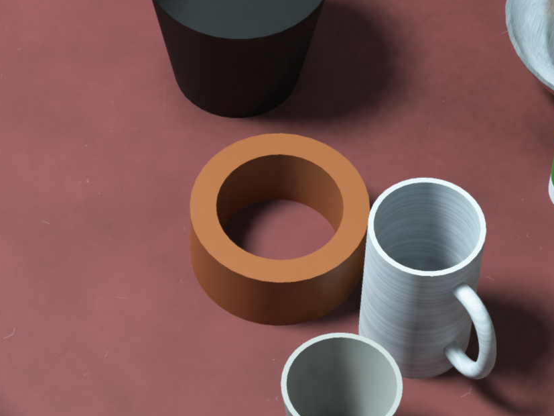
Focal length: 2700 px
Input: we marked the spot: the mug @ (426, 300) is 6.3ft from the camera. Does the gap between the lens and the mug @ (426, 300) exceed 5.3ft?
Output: Yes.
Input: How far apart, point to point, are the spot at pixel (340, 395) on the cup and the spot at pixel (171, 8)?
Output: 1.1ft.
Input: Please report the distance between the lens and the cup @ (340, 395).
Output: 6.4ft.
